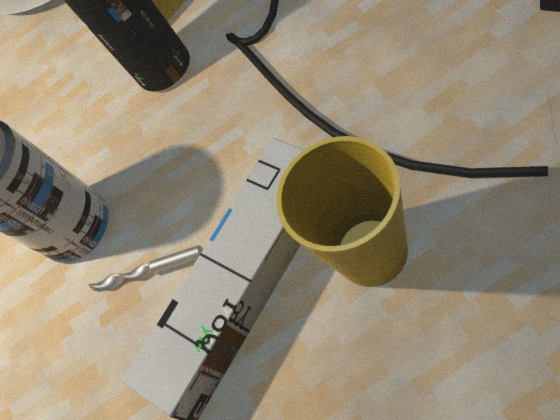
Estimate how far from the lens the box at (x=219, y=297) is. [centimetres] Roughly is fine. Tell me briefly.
Depth: 43 cm.
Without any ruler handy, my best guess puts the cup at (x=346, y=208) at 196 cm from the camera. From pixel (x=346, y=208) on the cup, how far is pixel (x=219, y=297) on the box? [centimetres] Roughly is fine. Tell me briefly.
10 cm
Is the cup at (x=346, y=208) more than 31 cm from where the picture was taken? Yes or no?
yes
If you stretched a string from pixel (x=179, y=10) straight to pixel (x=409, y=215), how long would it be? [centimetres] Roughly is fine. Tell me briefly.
My estimate is 31 cm.
